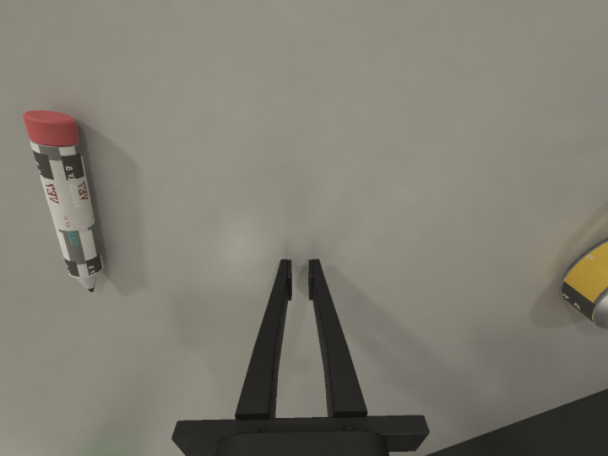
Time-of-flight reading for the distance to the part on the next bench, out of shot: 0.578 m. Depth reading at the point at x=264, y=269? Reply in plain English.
Somewhere near 0.181 m.
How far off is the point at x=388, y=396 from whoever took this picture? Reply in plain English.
The camera is 0.308 m from the point at x=388, y=396.
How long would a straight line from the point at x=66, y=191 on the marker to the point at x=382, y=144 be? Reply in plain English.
About 0.165 m apart.
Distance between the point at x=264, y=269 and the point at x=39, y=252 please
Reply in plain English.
Roughly 0.144 m.
